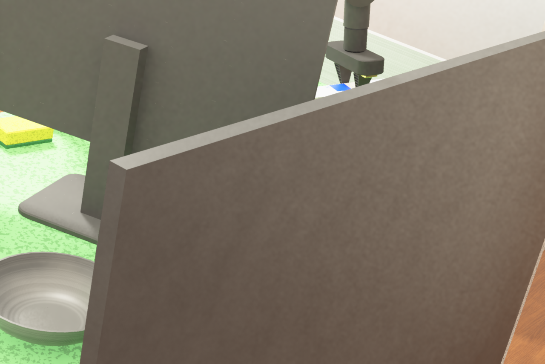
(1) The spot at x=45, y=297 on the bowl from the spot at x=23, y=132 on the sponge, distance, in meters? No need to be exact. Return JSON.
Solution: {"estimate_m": 0.5}
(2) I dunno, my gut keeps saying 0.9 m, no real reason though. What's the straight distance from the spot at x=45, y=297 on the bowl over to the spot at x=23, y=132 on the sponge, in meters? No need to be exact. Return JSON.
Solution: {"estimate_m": 0.5}
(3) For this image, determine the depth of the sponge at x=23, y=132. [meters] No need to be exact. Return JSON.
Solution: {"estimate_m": 1.7}
